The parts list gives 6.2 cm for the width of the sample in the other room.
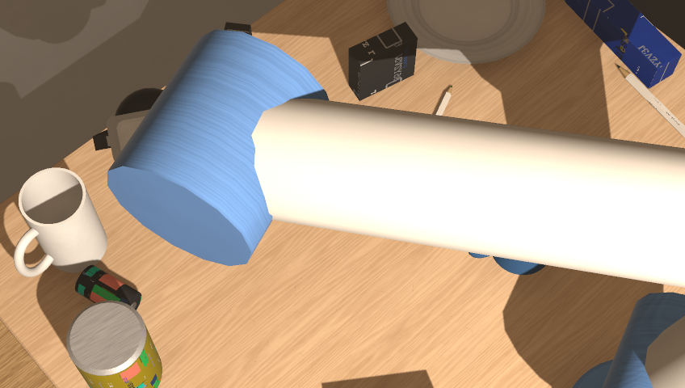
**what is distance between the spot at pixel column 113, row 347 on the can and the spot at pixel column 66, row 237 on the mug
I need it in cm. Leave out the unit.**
14.4

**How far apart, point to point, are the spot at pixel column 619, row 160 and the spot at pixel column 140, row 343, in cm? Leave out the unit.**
52.7

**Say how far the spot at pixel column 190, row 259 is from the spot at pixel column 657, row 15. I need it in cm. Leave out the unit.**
74.6

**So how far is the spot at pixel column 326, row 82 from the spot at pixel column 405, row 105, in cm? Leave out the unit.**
9.6

